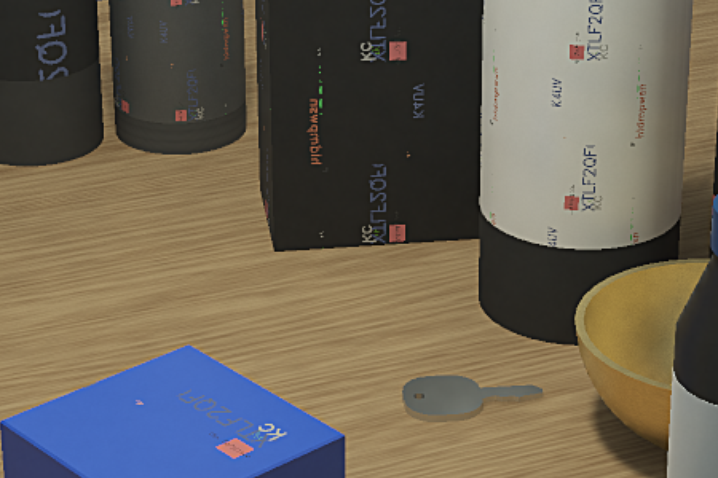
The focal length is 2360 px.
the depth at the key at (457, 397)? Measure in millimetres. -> Relative to the camera, the key at (457, 397) sits at a depth of 838mm.
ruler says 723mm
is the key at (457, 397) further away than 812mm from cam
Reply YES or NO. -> NO
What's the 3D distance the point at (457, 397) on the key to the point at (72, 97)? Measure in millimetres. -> Measured point to point, the point at (457, 397) on the key and the point at (72, 97) are 232mm apart.
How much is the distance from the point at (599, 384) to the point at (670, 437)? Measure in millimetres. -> Going straight from the point at (599, 384) to the point at (670, 437) covers 78mm.
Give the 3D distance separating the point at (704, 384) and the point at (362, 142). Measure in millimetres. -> A straight line from the point at (704, 384) to the point at (362, 142) would be 244mm long.
